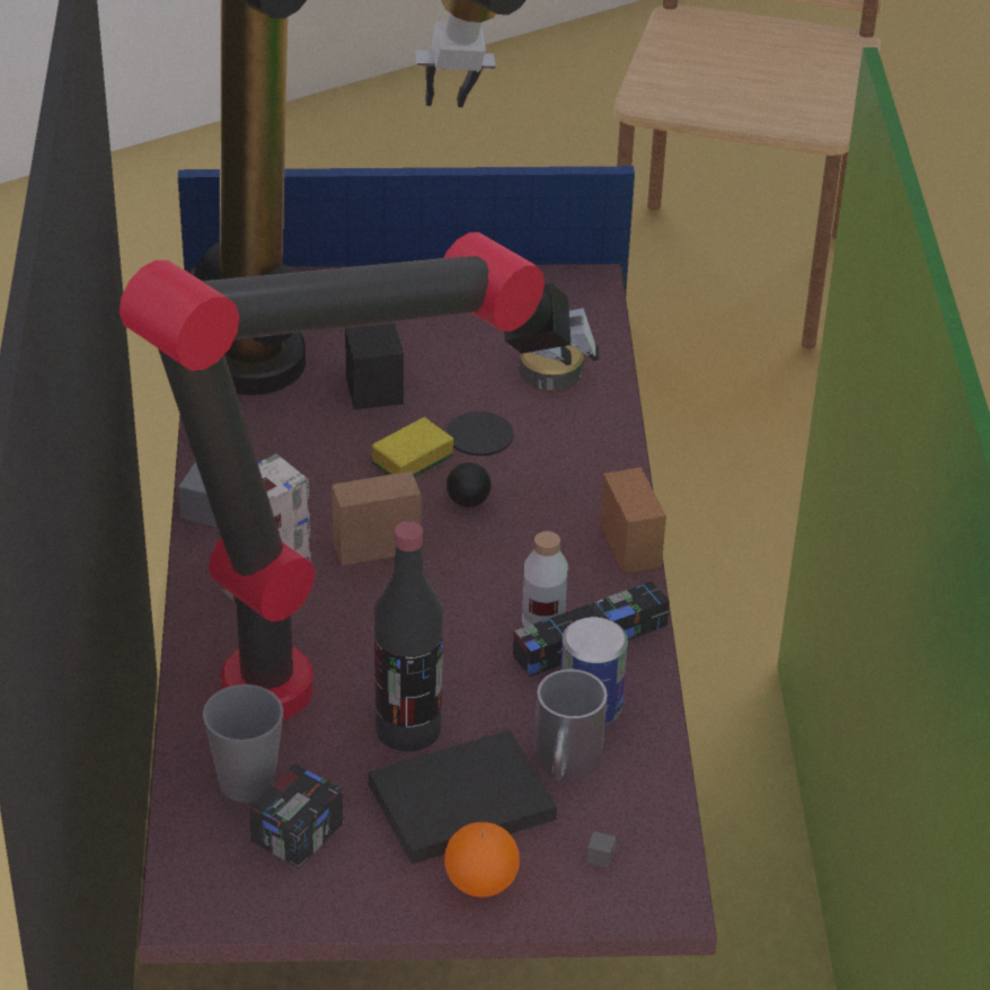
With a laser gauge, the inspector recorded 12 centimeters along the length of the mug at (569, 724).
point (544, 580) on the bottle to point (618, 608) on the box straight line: 10 centimeters
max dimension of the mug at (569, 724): 12 centimeters
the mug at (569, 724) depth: 270 centimeters
